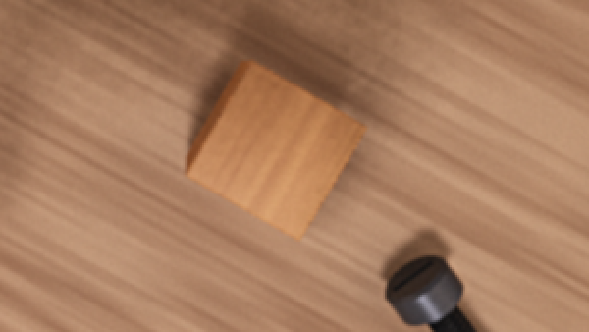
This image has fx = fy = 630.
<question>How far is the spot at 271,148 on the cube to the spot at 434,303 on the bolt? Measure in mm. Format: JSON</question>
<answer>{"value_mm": 61}</answer>
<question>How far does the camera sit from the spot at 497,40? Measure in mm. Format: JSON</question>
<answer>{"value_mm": 187}</answer>
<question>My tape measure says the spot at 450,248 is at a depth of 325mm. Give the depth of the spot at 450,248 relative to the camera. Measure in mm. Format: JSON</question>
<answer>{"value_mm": 325}</answer>
